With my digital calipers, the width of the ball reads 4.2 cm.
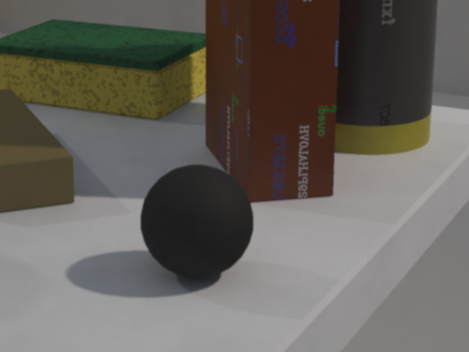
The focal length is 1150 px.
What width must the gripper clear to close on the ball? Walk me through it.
Physical span = 4.2 cm (your figure)
There's nothing to calculate: the width is 4.2 cm.
